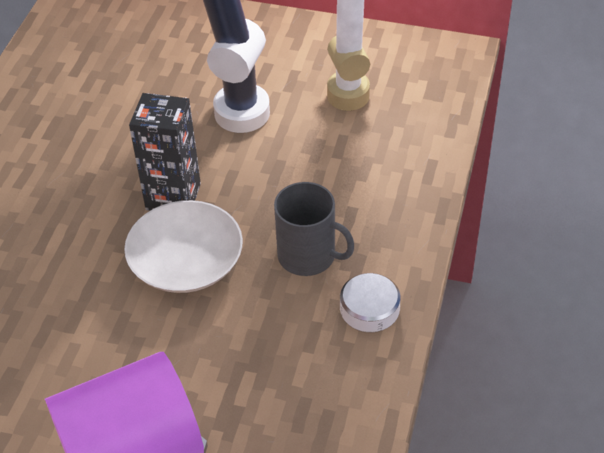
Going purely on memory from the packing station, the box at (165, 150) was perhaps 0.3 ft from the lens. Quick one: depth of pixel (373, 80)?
Estimated at 6.3 ft.
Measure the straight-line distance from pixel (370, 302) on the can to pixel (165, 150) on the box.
Straight line: 1.2 ft.
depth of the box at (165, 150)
5.3 ft, roughly.
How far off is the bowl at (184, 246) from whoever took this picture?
Maybe 5.5 ft.
